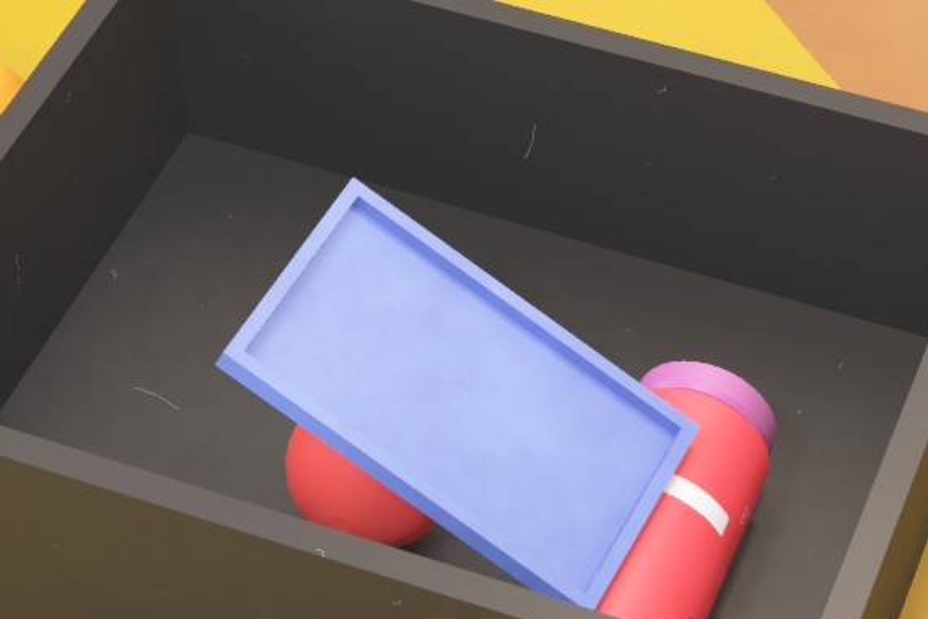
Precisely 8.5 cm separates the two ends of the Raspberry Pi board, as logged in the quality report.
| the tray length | 16.5 cm |
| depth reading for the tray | 104.6 cm |
